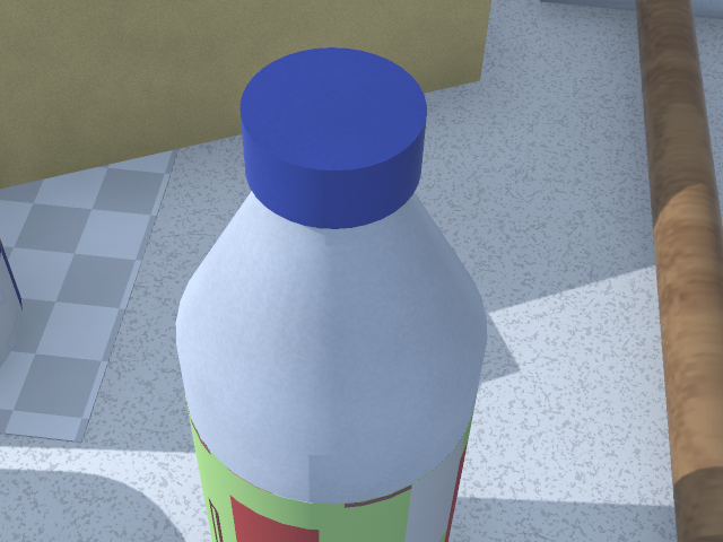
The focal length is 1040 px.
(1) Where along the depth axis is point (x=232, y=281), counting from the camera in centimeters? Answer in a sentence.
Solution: The depth is 18.6 centimetres.
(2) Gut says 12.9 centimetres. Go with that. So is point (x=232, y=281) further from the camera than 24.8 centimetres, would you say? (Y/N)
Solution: N
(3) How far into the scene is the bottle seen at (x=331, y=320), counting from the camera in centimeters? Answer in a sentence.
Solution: The bottle seen at (x=331, y=320) sits about 17.9 centimetres away.
